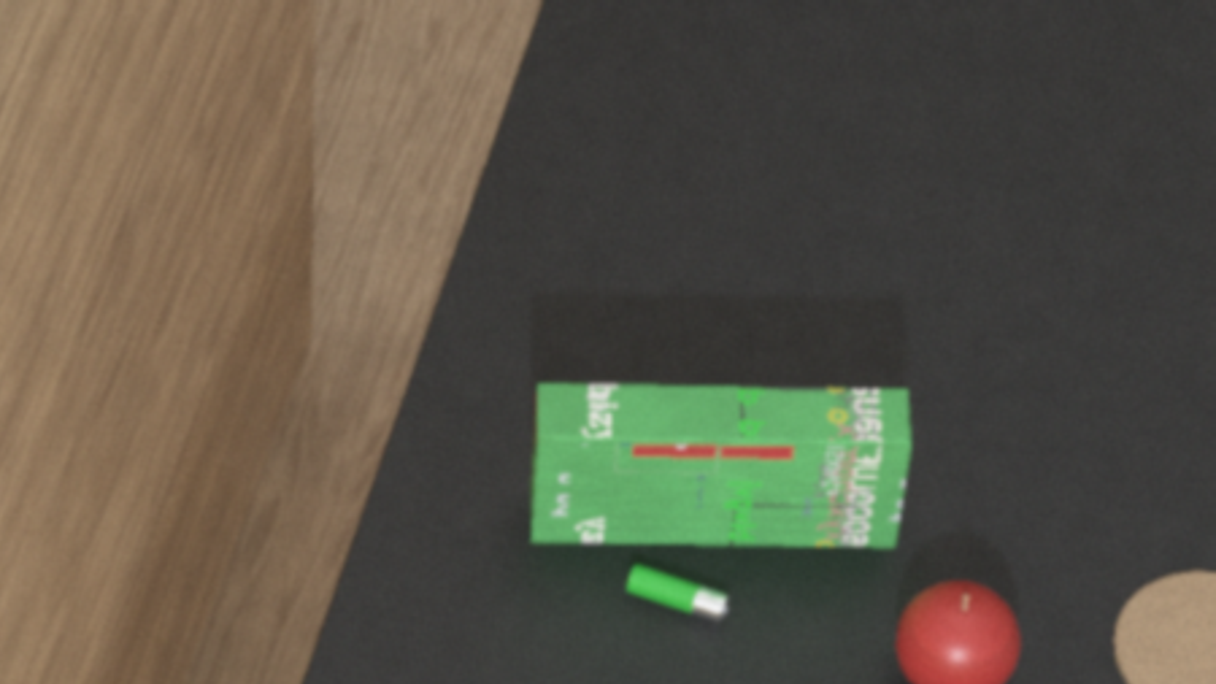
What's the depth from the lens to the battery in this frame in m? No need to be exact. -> 2.6 m
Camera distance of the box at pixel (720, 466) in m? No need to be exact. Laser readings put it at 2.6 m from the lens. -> 2.6 m
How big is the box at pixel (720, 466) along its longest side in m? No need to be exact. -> 0.2 m
